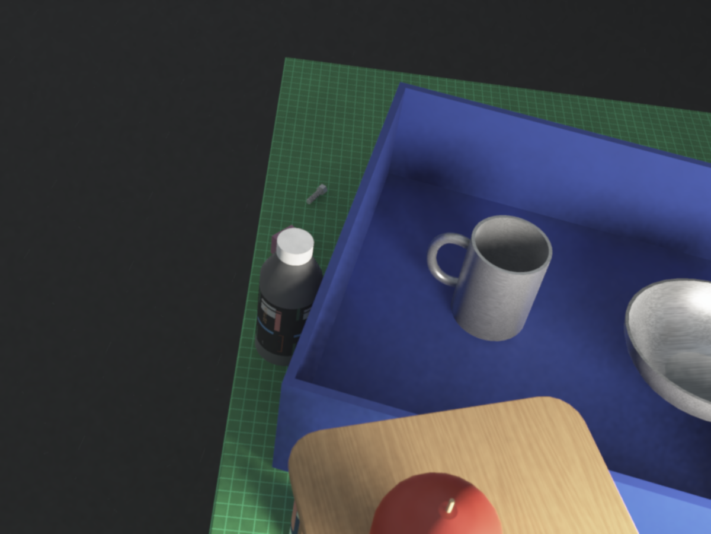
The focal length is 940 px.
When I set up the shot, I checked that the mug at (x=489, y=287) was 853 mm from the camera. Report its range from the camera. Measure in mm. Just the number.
853

